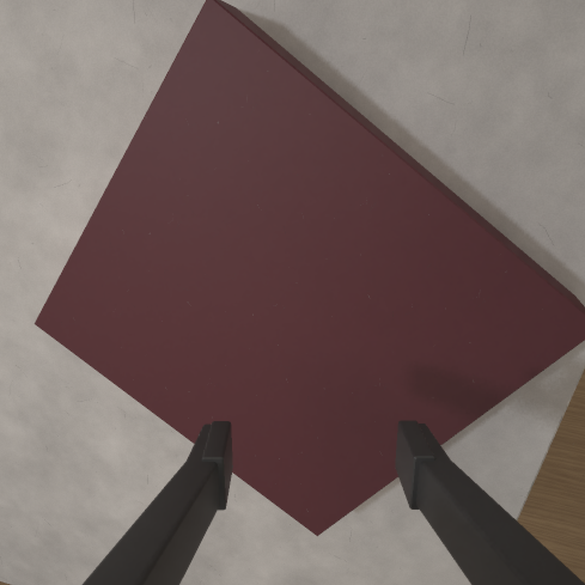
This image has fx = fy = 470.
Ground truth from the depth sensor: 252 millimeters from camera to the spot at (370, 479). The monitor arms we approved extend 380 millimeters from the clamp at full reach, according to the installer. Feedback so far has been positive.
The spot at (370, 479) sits 252 millimeters from the camera.
